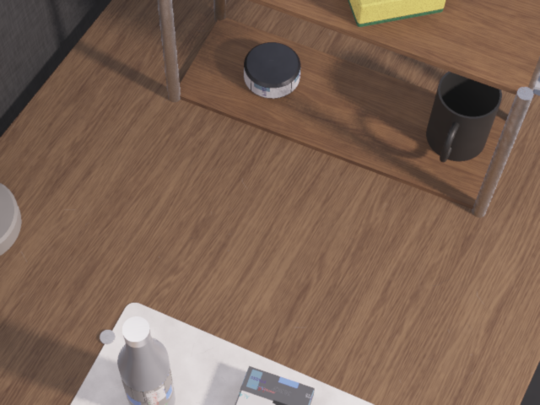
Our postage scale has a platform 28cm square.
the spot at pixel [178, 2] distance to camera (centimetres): 169
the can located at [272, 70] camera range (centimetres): 157
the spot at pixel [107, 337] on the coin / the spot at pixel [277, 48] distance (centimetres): 51
